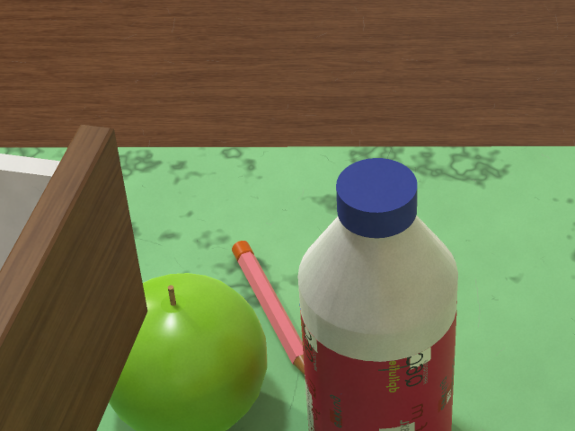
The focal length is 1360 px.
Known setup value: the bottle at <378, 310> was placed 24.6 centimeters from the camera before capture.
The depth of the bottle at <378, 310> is 24.6 centimeters.
